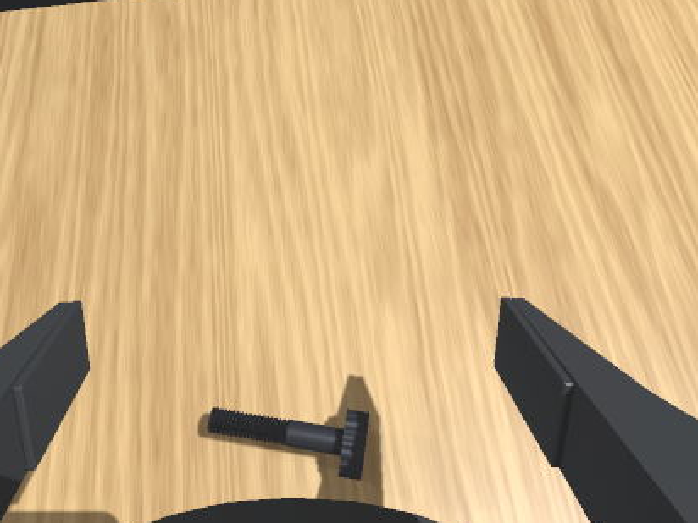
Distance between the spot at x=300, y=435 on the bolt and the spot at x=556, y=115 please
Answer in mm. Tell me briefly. About 156 millimetres, straight-line.
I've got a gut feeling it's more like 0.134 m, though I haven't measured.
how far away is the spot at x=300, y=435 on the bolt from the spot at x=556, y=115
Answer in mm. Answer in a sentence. I'd say 156 millimetres.
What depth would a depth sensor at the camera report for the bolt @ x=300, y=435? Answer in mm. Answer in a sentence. The camera is 192 millimetres from the bolt @ x=300, y=435.
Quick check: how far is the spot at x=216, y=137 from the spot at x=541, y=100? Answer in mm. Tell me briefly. 126 millimetres
